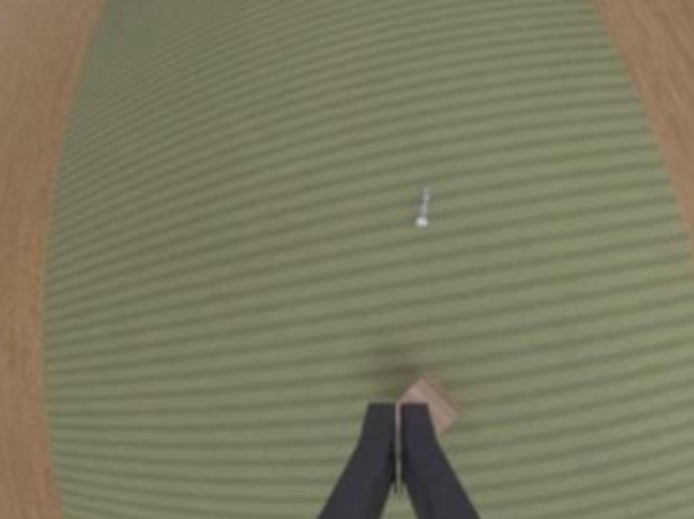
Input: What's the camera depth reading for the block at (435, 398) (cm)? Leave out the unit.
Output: 23.8
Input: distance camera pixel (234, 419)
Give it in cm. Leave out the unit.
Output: 31
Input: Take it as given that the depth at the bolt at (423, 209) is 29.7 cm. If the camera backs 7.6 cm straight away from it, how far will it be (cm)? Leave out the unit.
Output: 37.3
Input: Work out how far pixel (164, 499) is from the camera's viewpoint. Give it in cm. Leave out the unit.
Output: 31.5
